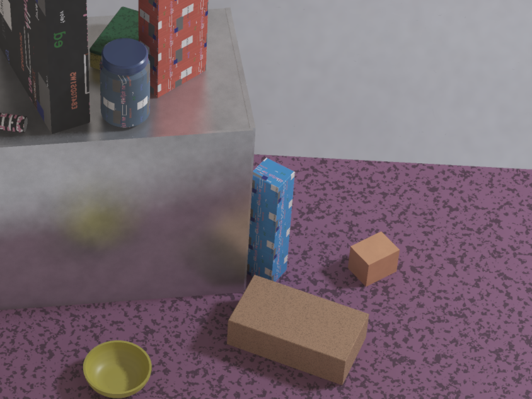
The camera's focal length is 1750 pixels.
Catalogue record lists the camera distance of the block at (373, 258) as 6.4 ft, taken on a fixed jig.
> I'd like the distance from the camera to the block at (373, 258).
6.4 ft
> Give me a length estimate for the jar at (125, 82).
~0.3 ft
